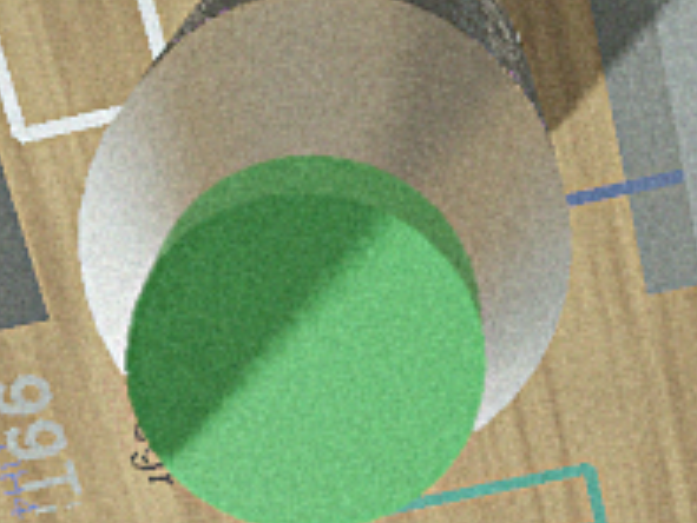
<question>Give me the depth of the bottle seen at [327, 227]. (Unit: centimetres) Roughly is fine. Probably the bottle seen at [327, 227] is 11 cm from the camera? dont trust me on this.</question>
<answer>approximately 14 cm</answer>
